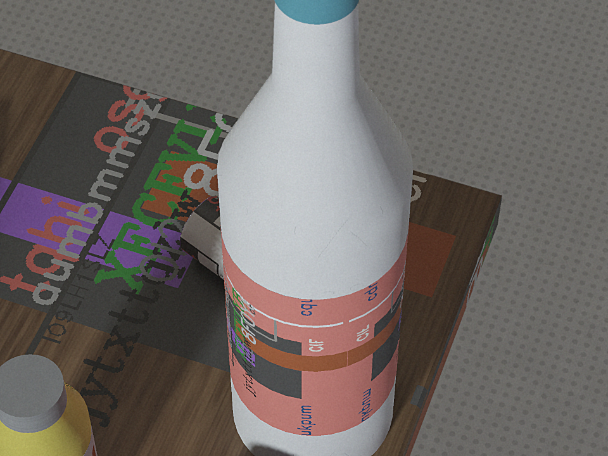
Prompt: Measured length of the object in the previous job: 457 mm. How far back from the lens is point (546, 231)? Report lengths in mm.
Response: 1635 mm

